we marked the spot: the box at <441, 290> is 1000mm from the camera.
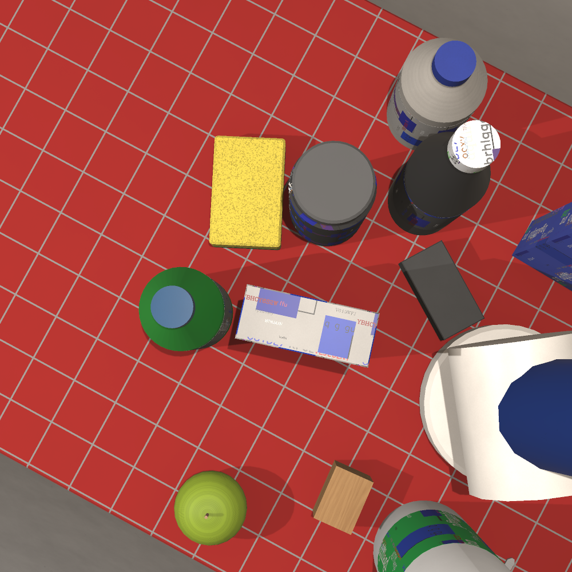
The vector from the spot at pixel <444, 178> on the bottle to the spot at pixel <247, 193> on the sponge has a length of 281mm.
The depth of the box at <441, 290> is 1000mm.
